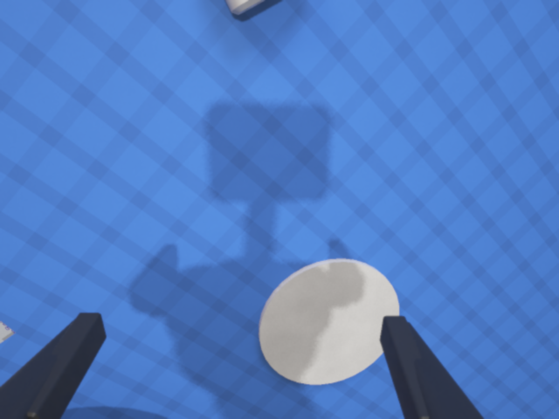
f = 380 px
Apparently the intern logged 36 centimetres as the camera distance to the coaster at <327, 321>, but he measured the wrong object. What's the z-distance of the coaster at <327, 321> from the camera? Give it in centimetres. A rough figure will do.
23 centimetres

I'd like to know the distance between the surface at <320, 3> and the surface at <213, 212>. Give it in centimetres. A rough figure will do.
11 centimetres

